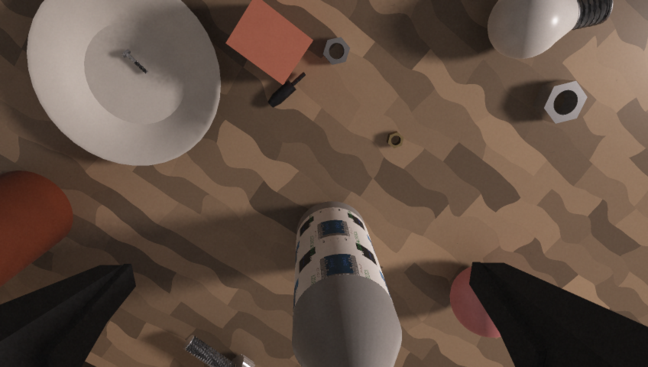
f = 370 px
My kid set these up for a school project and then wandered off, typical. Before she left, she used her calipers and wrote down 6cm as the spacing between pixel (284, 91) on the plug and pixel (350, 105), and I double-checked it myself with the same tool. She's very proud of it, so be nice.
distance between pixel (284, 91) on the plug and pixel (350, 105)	6cm
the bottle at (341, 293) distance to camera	22cm
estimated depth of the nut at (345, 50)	31cm
